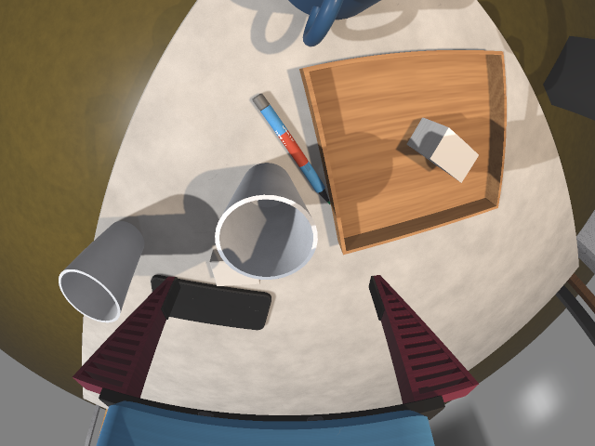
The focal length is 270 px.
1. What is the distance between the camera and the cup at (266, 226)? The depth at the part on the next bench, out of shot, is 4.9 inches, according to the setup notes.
Around 9.5 inches
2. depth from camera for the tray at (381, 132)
Around 9.2 inches
